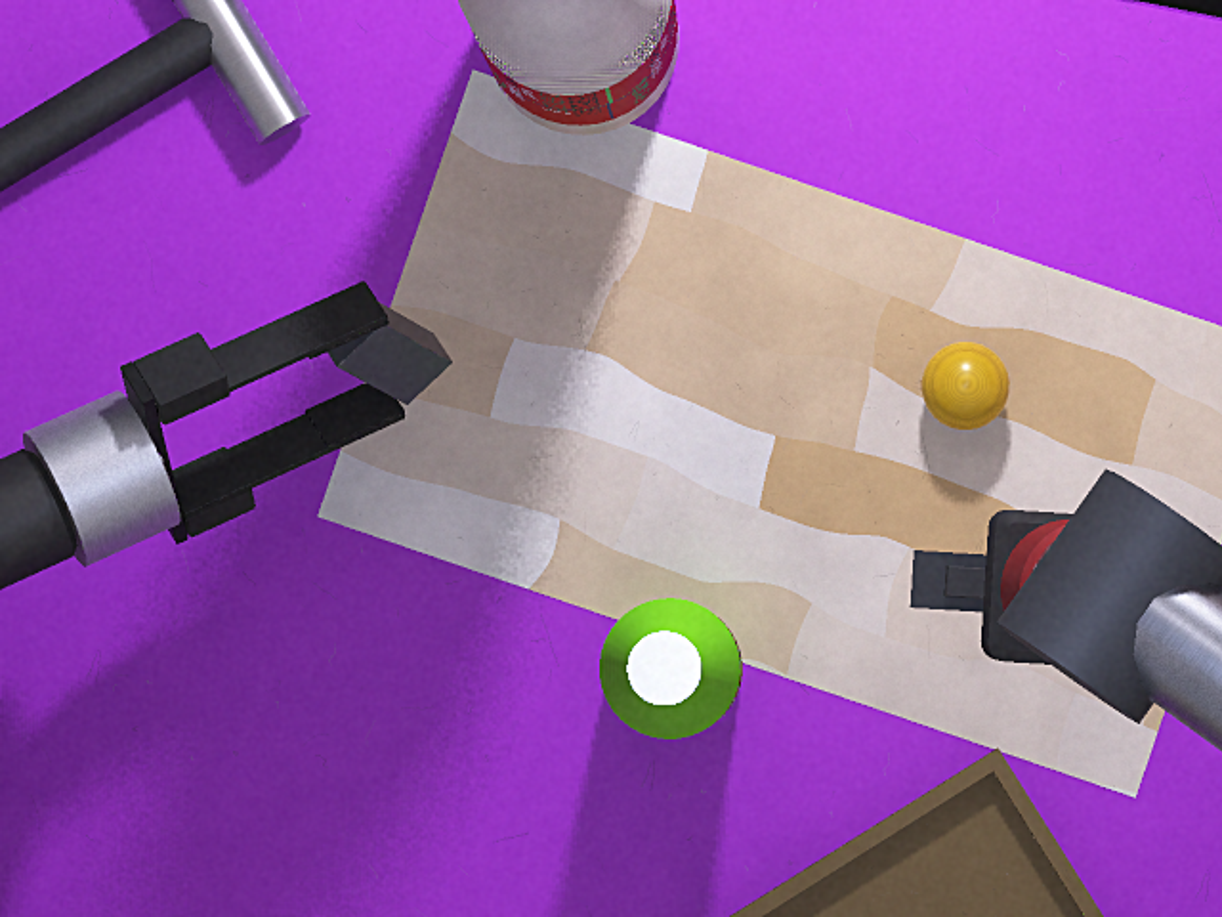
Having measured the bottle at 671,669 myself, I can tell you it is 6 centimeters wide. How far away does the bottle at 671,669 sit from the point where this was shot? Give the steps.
Real size = 6.0 cm (given)
Edges: (600, 668), (741, 668)
Apparent size = 741 - 600 = 141 px
Focal length ~ 4970 px
Distance = focal length * real size / apparent size = 4970 * 6.0 / 141 = 211.5 cm
